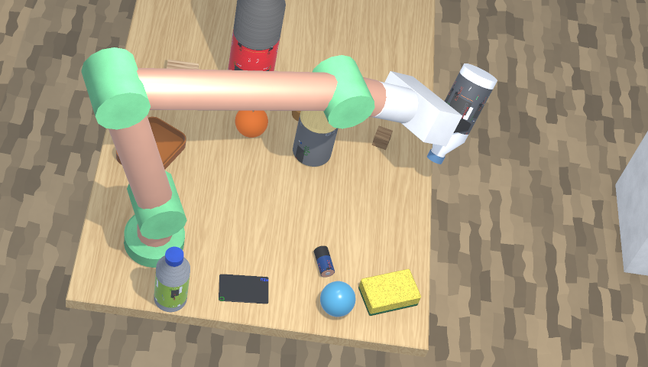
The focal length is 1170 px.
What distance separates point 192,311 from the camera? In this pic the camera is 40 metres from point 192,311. That 40 metres doesn't fit this picture. I'd estimate 1.98 metres.
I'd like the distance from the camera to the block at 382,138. It's roughly 2.23 metres from the lens.
